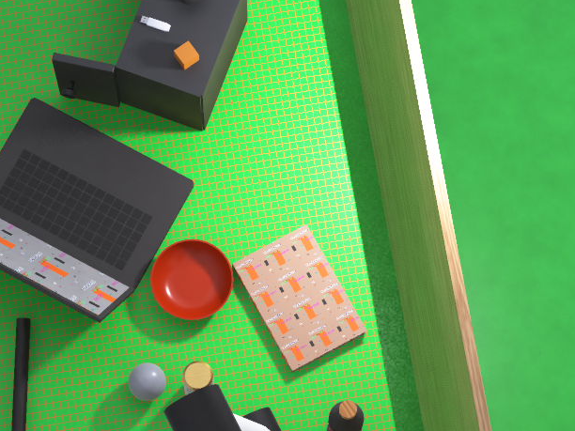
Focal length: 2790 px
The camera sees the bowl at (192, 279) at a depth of 4.96m.
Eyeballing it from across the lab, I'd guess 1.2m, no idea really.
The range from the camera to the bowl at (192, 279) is 4.96m.
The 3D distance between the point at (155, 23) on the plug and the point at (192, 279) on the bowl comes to 0.47m.
